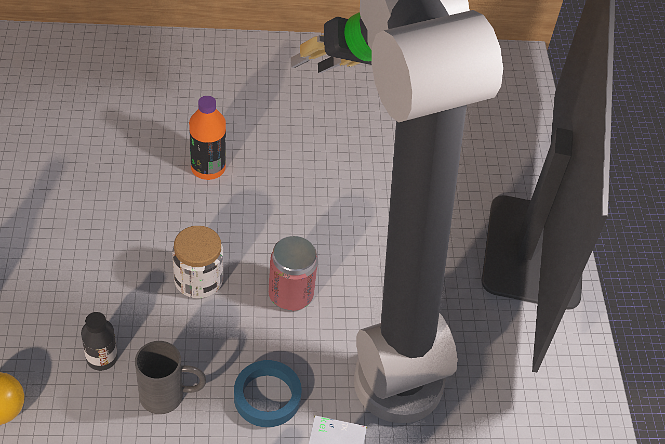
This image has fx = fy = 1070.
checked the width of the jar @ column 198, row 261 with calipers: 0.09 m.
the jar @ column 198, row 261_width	0.09 m
